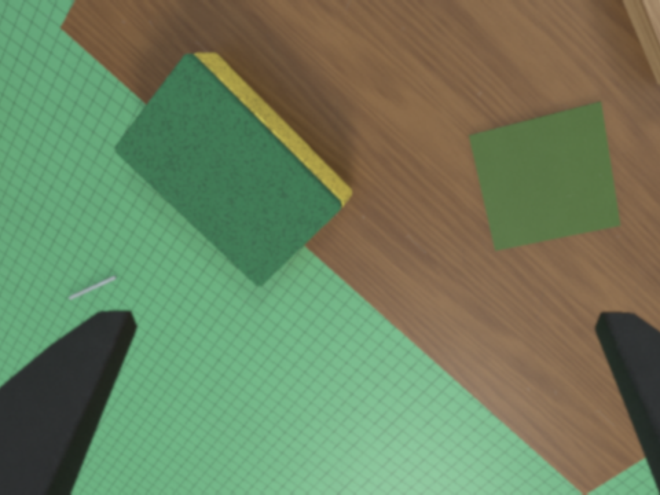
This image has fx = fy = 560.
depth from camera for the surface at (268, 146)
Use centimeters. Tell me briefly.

Roughly 29.3 centimetres.

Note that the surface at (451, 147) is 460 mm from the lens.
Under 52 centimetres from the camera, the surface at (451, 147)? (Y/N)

Y

